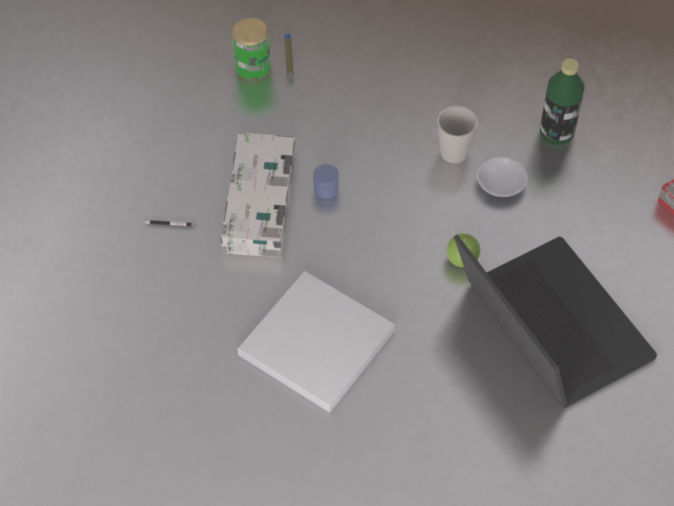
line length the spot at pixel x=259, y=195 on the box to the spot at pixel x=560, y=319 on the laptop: 60 centimetres.
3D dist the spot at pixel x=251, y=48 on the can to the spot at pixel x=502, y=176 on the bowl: 56 centimetres.
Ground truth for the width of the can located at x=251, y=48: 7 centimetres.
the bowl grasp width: 9 centimetres.
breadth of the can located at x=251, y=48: 7 centimetres.
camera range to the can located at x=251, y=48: 266 centimetres.
